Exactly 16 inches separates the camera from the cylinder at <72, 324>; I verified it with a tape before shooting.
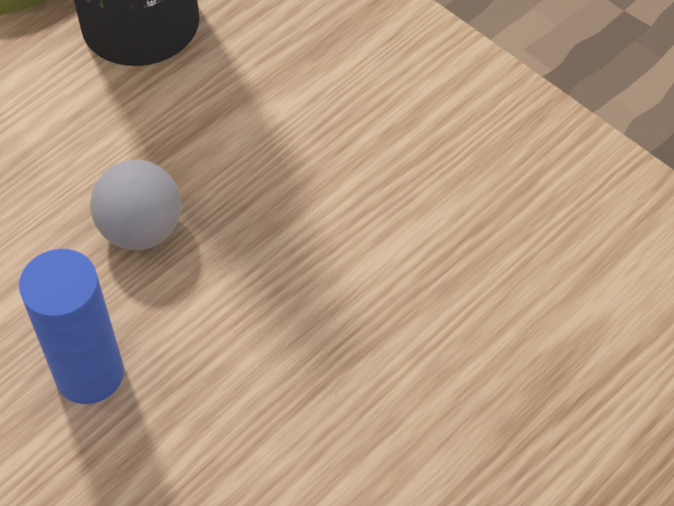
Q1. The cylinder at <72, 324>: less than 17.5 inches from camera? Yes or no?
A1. Yes

